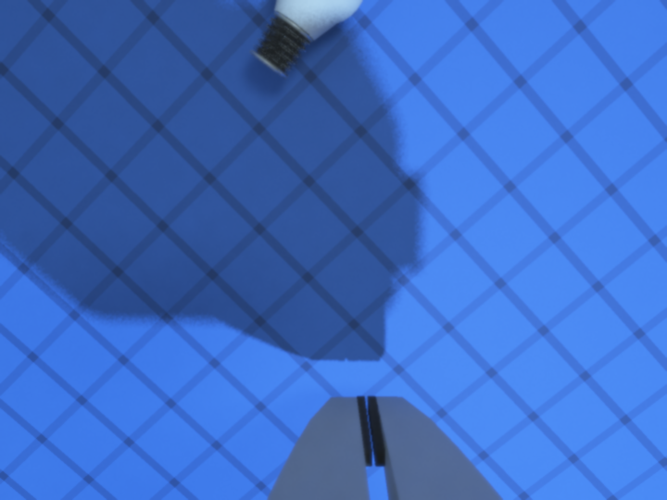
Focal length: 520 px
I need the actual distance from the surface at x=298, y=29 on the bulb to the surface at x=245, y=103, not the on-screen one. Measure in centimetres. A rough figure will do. 3
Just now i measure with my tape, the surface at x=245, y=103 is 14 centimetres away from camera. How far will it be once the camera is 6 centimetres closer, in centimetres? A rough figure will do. 8
